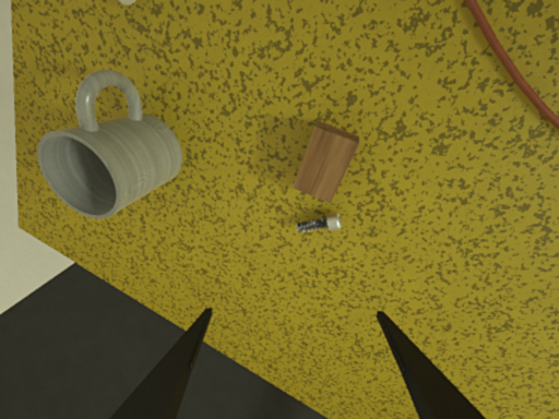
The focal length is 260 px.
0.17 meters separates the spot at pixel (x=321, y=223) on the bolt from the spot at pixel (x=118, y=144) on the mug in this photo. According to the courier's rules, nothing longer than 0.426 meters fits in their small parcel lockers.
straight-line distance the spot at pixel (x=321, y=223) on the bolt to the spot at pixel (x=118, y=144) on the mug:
0.17 meters.
